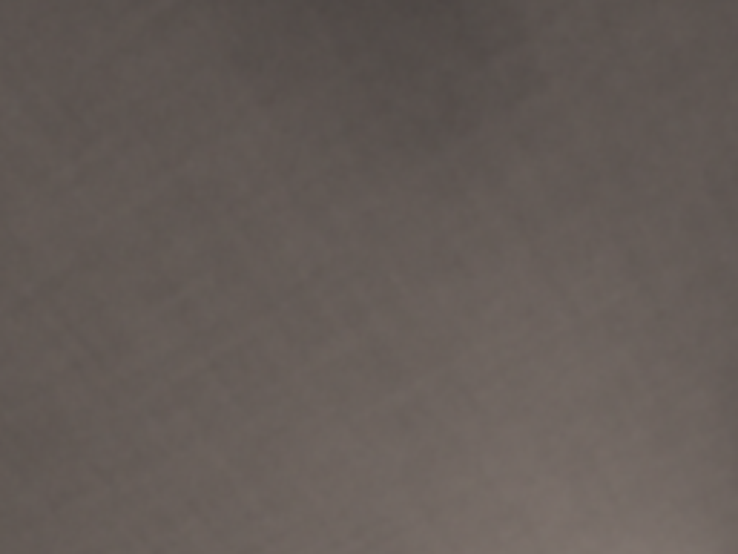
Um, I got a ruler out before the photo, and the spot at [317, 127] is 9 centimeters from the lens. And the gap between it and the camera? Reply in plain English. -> The spot at [317, 127] has a depth from the camera of 9 centimeters.
